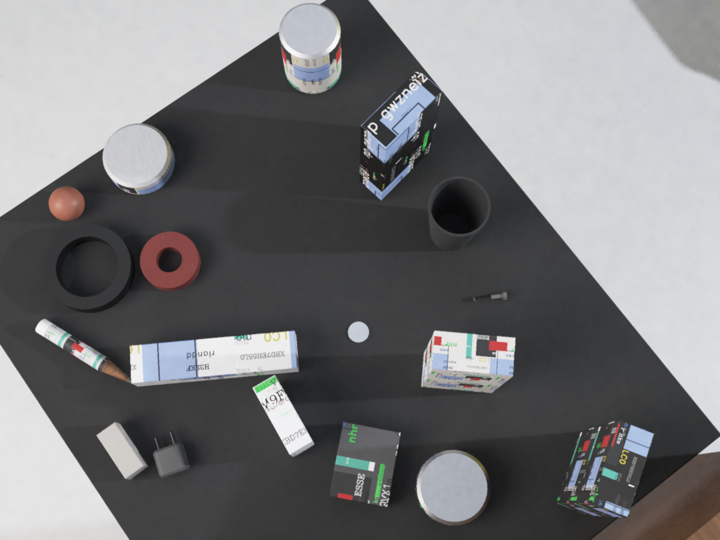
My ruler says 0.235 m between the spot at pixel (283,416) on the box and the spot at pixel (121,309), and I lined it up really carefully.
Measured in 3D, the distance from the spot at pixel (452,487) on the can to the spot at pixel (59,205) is 0.526 m.
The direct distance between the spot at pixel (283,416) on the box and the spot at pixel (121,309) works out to 0.235 m.
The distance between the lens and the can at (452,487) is 1.022 m.
